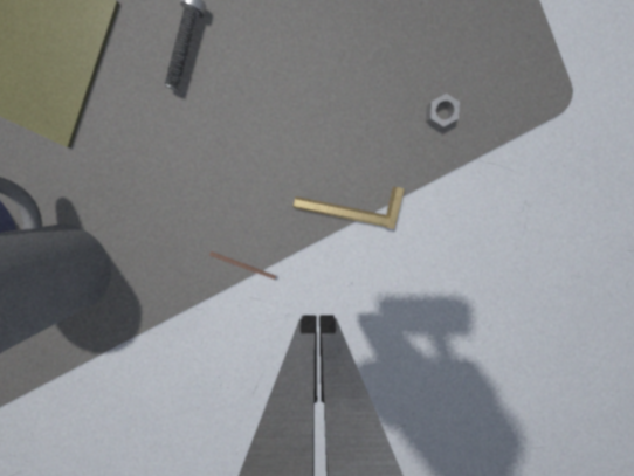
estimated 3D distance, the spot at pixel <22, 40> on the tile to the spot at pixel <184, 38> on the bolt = 12 centimeters.
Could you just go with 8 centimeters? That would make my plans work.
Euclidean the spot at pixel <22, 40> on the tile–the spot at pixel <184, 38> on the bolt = 12 centimeters.
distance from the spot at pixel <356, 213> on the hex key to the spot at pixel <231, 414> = 20 centimeters.
